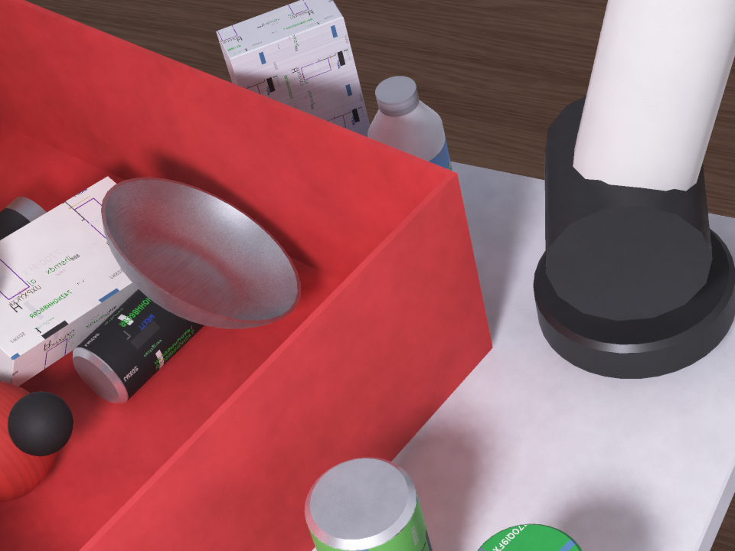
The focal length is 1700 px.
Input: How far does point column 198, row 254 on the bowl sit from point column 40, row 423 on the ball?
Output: roughly 19.9 centimetres
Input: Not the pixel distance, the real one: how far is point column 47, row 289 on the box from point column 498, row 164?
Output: roughly 150.5 centimetres
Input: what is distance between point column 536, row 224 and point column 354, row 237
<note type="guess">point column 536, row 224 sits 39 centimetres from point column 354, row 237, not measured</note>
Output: roughly 15.2 centimetres
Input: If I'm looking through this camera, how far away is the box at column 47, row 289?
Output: roughly 123 centimetres
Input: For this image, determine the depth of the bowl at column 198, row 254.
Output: roughly 124.4 centimetres
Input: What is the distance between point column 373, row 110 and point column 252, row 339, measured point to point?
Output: roughly 159 centimetres
